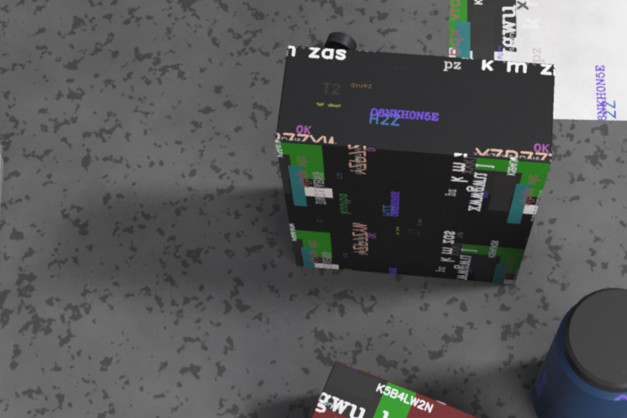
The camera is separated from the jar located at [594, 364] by 70.7 centimeters.
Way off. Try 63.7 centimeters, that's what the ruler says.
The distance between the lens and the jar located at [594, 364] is 63.7 centimeters.
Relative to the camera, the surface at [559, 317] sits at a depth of 78.6 centimeters.
